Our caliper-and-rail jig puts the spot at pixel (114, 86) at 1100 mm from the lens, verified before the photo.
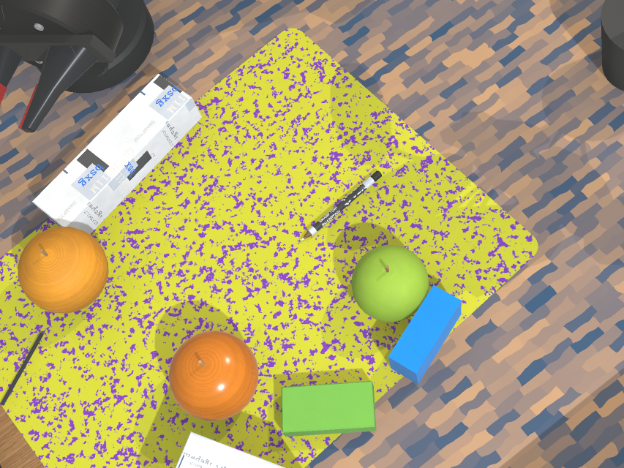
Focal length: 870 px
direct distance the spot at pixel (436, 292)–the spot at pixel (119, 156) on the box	395 mm
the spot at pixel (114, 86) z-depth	1100 mm
